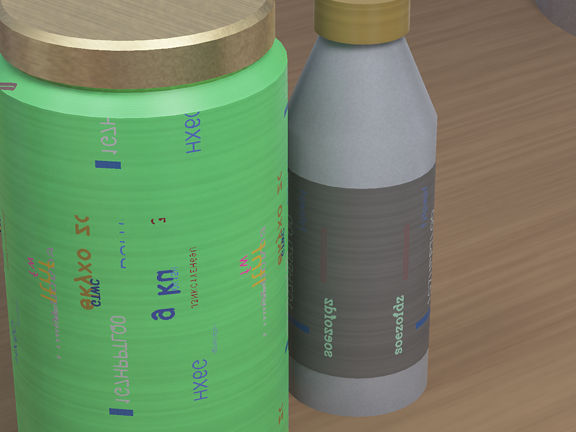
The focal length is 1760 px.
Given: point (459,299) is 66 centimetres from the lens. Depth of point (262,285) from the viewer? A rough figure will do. about 52 centimetres
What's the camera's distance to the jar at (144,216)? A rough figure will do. about 49 centimetres
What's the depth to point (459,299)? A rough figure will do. 66 centimetres
